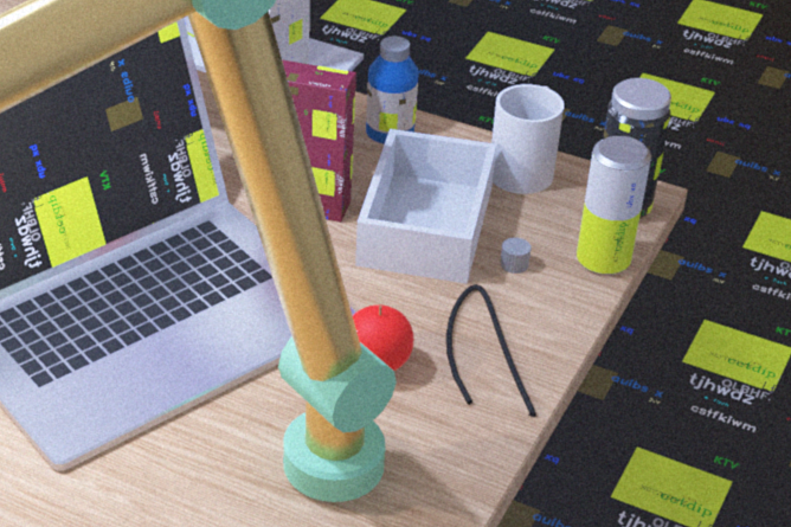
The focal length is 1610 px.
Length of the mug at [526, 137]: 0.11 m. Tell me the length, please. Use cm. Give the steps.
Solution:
Actual size = 11.0 cm, as given
Answer: 11.0 cm
